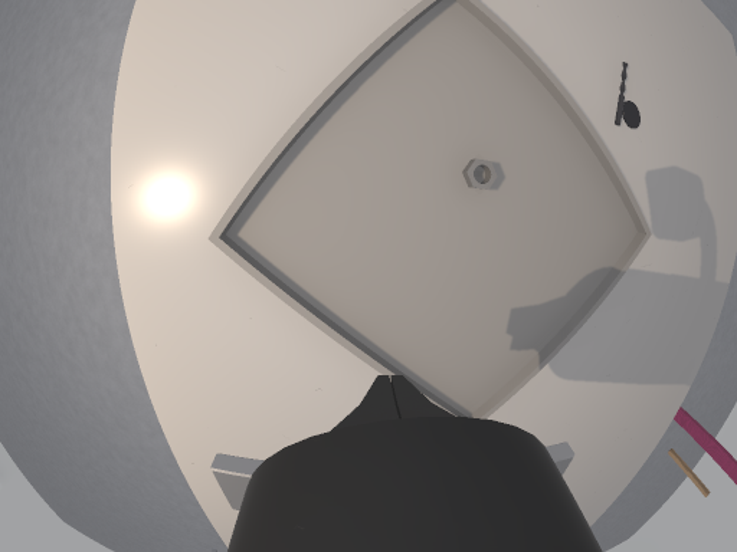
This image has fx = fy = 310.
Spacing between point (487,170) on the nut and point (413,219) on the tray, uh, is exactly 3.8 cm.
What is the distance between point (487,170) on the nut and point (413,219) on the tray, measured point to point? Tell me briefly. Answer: Straight line: 3.8 cm.
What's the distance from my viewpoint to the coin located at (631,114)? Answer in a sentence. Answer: It's 11.1 cm away.
